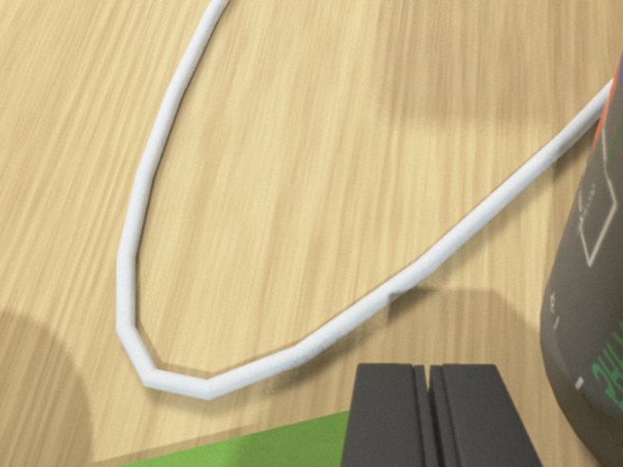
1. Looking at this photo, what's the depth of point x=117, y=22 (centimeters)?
Seen from the camera, point x=117, y=22 lies at a depth of 18.7cm.
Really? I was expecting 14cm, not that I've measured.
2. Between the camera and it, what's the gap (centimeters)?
Along the camera's viewing axis, point x=117, y=22 is 18.7cm out.
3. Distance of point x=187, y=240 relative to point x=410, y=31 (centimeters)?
Taking depth into account, point x=410, y=31 and point x=187, y=240 are 7.5cm apart.
